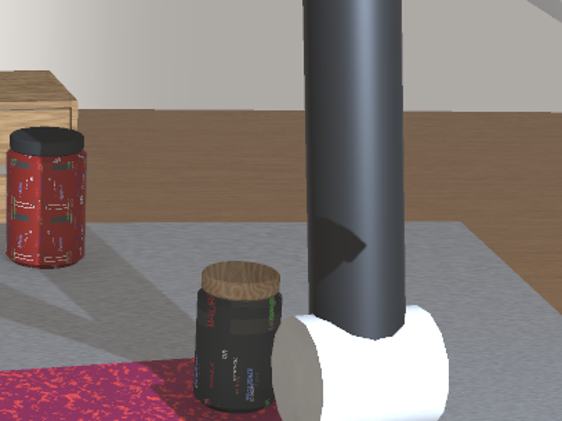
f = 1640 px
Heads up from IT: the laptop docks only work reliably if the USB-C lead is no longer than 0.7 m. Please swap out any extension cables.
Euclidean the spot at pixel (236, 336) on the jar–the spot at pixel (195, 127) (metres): 4.3
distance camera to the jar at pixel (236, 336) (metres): 1.3
